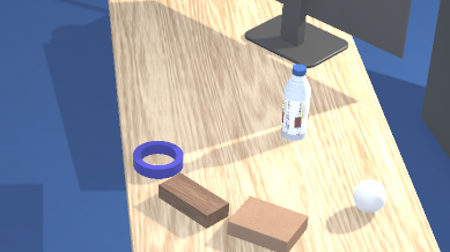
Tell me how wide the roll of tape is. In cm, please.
10 cm

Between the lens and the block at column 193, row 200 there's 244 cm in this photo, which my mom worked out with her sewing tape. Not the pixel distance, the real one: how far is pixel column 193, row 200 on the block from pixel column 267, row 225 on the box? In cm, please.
17 cm

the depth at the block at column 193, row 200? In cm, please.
244 cm

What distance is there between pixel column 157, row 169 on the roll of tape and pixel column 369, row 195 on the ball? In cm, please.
45 cm

